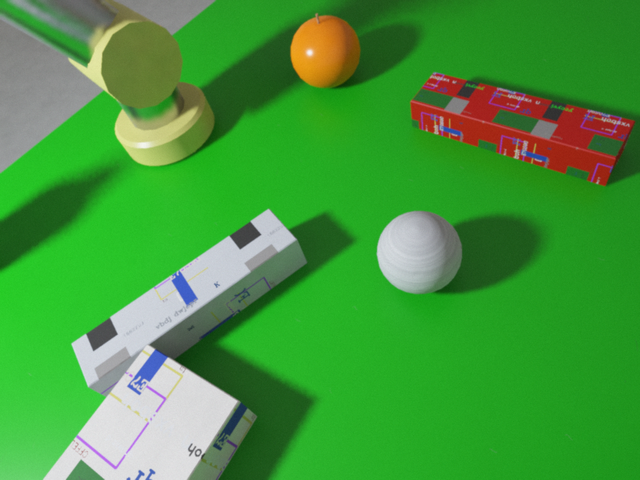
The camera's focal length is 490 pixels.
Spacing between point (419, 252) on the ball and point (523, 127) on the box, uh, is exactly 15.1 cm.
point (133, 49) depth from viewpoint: 39.9 cm
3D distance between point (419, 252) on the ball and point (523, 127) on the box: 15.1 cm
